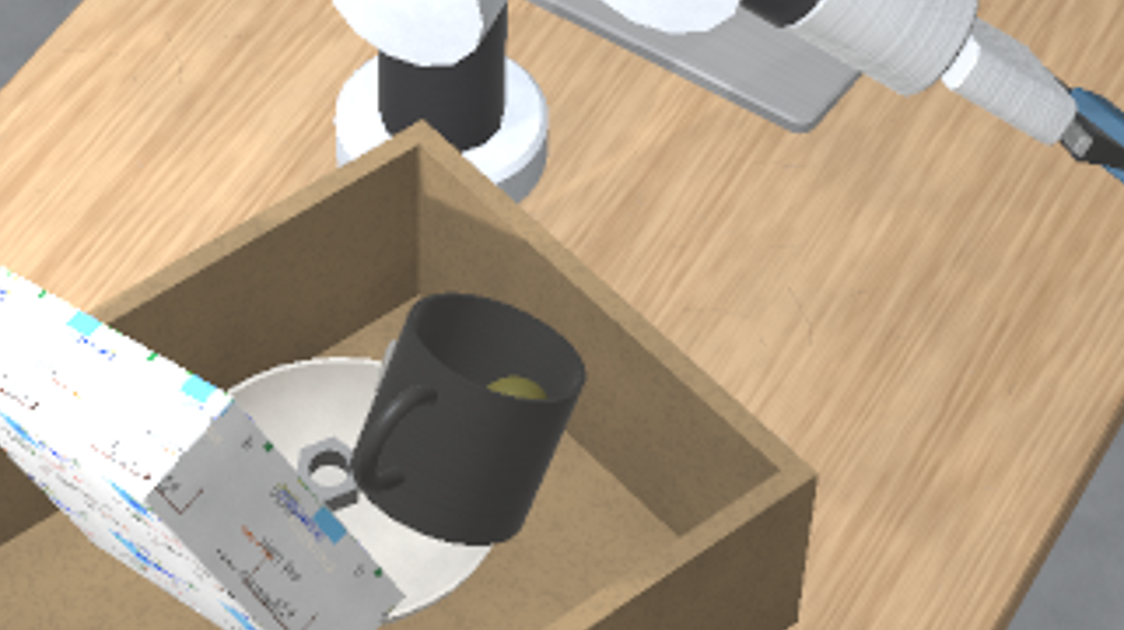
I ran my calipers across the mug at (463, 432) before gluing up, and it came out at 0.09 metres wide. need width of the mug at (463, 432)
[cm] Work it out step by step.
Physical span ≈ 9.0 cm, as given
Answer: 9.0 cm
